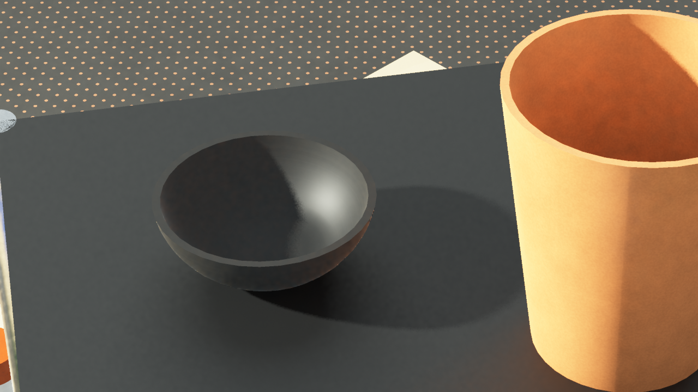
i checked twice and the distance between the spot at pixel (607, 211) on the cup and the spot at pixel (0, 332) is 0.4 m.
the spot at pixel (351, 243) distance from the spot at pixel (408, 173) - 0.07 m
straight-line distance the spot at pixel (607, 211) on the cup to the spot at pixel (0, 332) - 0.4 m
